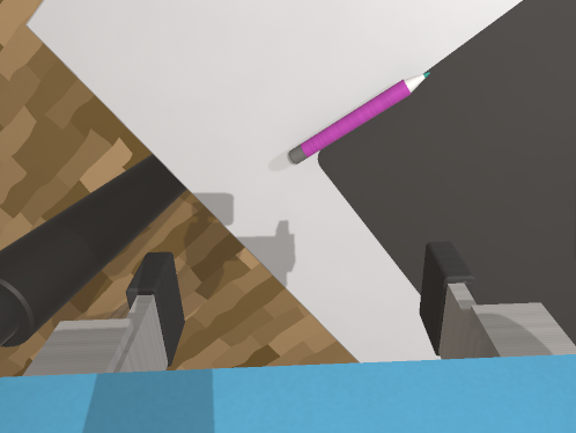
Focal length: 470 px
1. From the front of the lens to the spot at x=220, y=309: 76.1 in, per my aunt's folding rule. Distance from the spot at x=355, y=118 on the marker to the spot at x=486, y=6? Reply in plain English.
It comes to 6.1 in.
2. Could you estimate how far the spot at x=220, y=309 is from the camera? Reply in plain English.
The camera is 76.1 in from the spot at x=220, y=309.
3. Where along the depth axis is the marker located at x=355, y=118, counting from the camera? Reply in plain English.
18.4 in.
